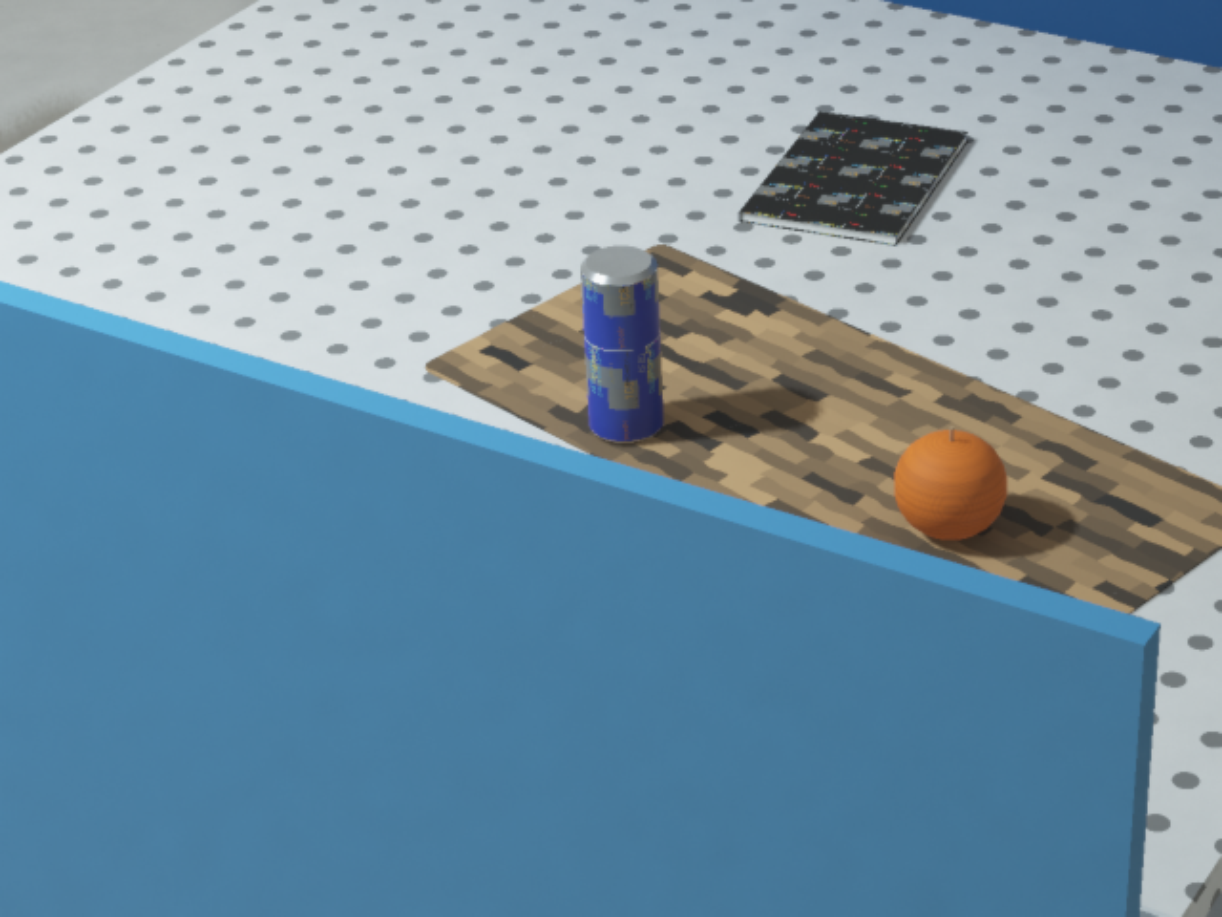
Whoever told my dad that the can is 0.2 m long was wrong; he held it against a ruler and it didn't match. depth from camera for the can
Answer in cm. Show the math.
Actual span ≈ 14.0 cm
Edge pixels: (618, 247), (626, 444)
Span in pixels = √((626 - 618)² + (444 - 247)²) = 197 px
Focal length ≈ 2880 px
Depth = focal length × actual span / span in pixels = 2880 × 14.0 / 197 = 204.7 cm
